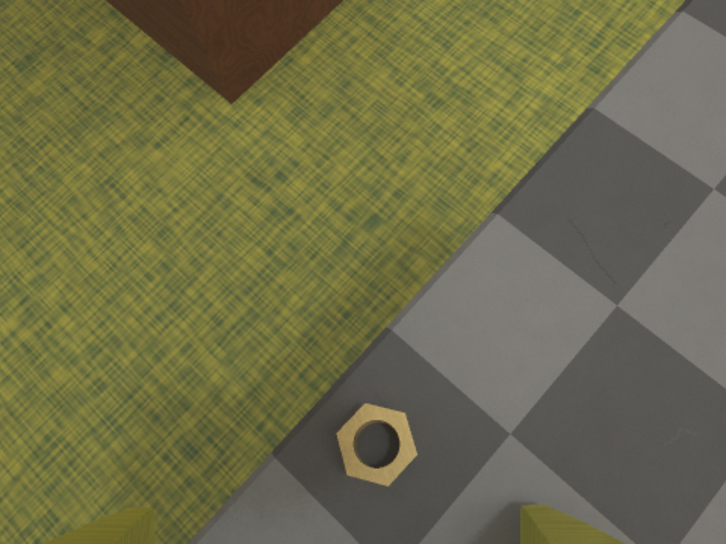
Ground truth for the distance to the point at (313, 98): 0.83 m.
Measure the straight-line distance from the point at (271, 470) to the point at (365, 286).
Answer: 0.614 m
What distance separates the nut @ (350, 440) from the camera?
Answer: 0.124 m
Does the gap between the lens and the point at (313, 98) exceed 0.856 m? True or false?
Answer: False
